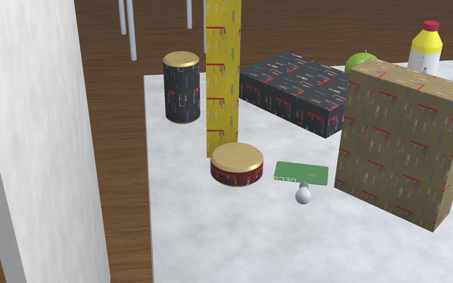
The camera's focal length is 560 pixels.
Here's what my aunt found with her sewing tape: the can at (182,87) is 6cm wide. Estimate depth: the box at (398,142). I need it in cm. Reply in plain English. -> The depth is 72cm.
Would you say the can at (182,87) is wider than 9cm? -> Nope.
